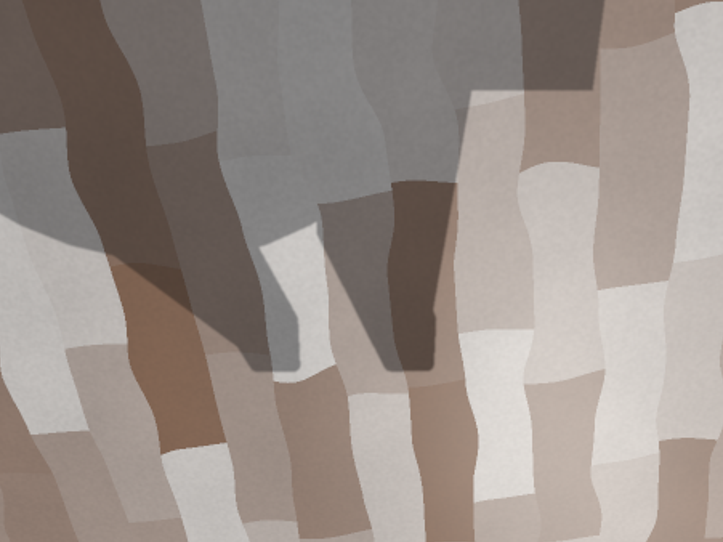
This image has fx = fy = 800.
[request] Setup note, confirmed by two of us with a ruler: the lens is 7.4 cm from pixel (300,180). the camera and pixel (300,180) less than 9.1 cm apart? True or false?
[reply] True.
